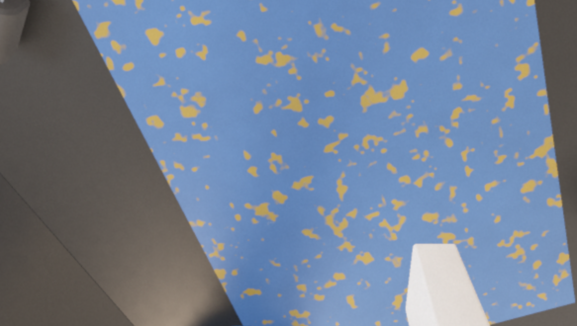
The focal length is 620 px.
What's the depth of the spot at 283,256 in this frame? 40 cm.
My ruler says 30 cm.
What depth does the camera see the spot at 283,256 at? 30 cm.
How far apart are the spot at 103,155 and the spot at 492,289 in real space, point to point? 20 cm.
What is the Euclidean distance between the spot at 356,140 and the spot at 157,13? 10 cm.
